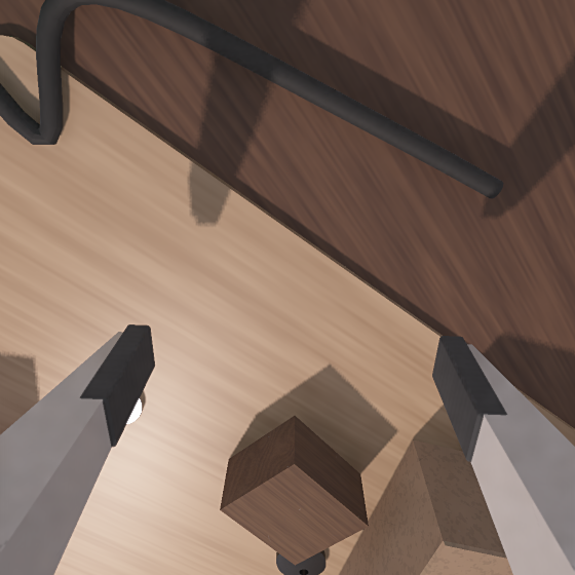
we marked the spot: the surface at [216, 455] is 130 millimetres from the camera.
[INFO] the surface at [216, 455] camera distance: 130 millimetres.
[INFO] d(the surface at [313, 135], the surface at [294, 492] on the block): 83 millimetres.
